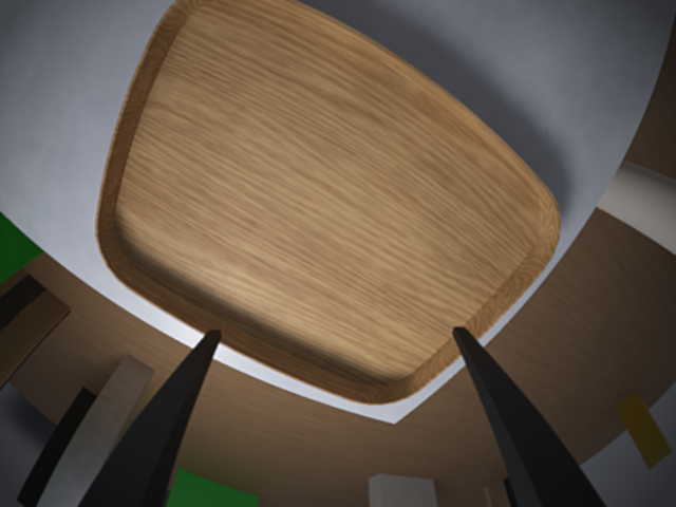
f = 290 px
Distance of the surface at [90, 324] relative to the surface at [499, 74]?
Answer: 1787 mm
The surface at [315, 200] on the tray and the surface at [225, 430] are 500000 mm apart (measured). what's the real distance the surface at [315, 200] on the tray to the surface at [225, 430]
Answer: Roughly 1796 mm. The 500000 mm figure must have the wrong number or unit.
